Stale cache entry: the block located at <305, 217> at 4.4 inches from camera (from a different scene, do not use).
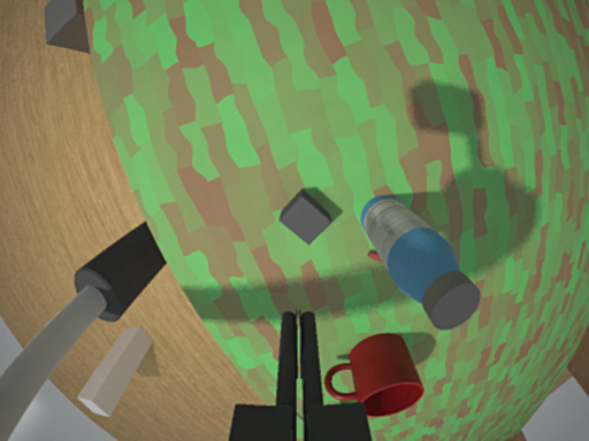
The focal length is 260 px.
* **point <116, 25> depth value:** 6.8 inches.
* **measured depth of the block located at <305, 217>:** 8.4 inches.
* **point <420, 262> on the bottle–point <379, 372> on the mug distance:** 7.1 inches.
